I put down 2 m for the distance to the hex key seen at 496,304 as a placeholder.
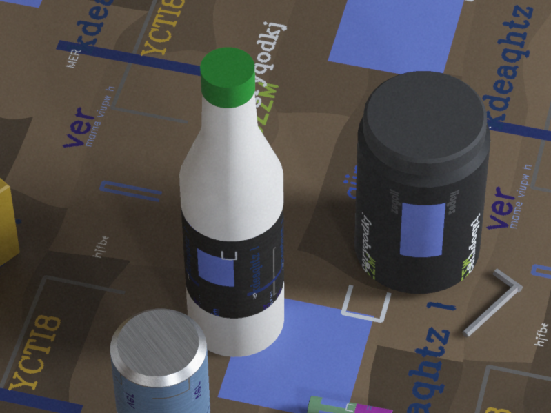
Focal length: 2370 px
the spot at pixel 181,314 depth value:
1.3 m
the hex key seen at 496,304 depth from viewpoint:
1.5 m
